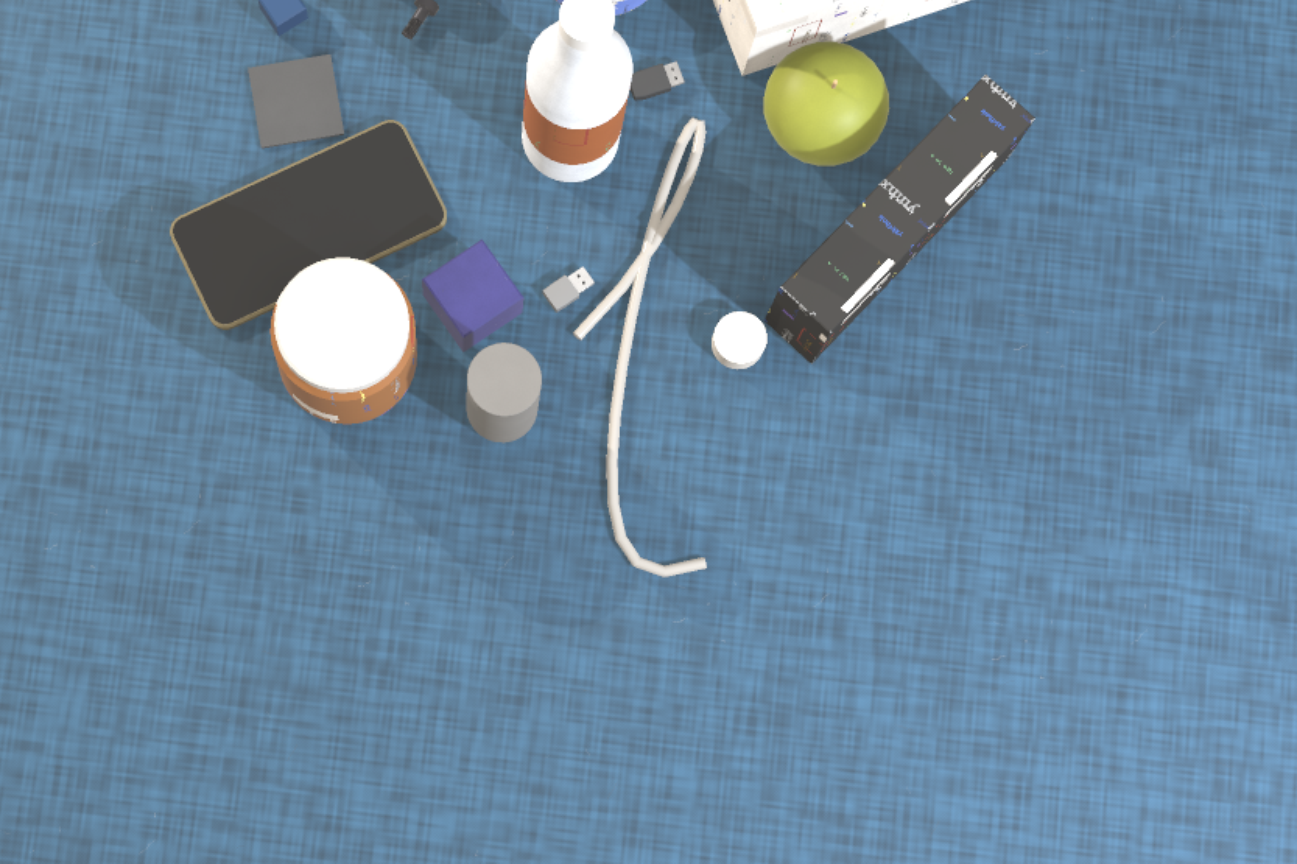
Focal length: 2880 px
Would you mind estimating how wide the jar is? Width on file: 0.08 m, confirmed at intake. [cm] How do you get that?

Actual span = 8.0 cm (from the question)
So the width is 8.0 cm.
